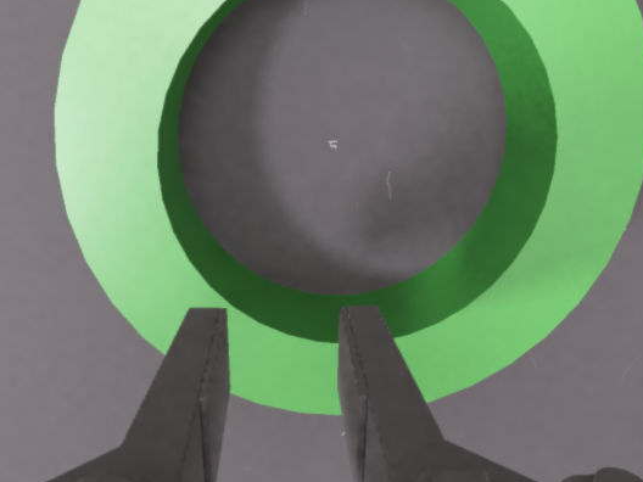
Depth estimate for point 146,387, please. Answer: 14.5 centimeters.
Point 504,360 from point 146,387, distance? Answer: 9.1 centimeters.
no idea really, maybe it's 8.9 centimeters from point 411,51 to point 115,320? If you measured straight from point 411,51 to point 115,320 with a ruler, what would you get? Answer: 9.6 centimeters.
